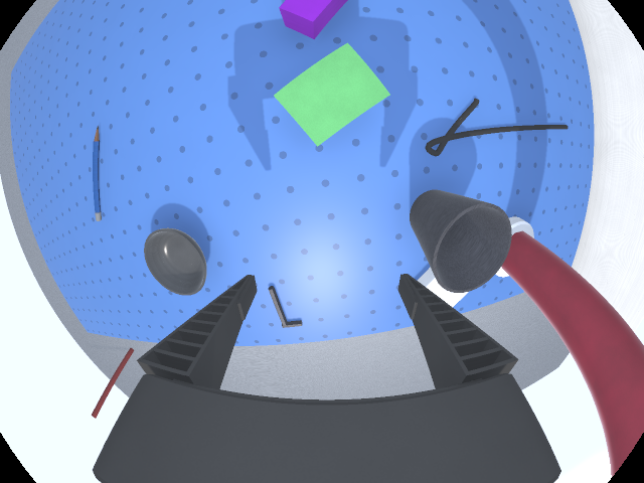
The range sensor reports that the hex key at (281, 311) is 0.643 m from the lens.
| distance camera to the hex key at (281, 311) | 0.643 m |
